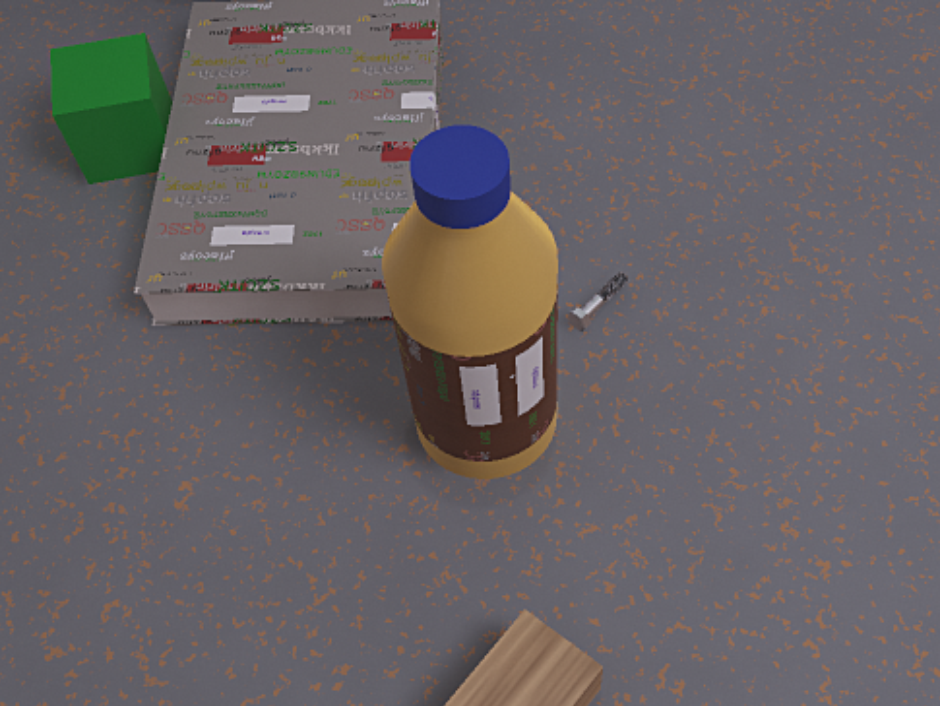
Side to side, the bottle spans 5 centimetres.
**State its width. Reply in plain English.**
Using the given value, 5 centimetres.

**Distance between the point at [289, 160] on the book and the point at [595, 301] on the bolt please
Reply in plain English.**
13.9 centimetres

